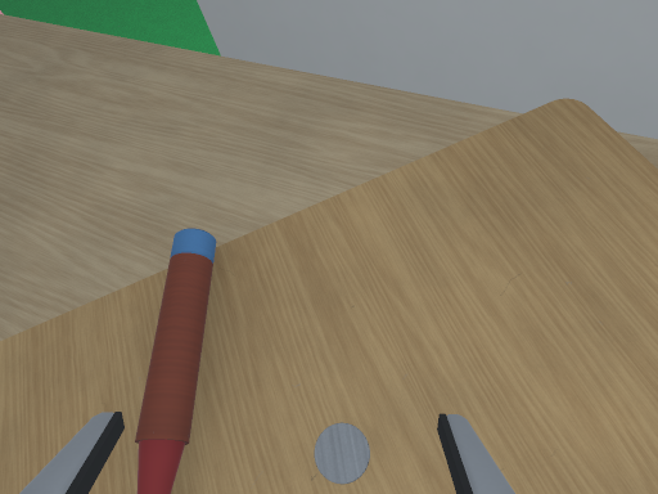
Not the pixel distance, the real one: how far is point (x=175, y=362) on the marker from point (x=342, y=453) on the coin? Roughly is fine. I'd say 7 cm.
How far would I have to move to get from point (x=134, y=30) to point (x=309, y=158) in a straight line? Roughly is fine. Just about 224 cm.
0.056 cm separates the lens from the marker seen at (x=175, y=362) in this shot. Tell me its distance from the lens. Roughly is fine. I think there's been a mix-up: it looks like 17 cm, not 0.056 cm.
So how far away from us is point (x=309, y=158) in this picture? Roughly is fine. Close to 23 cm.
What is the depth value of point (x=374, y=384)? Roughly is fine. Looks like 17 cm.
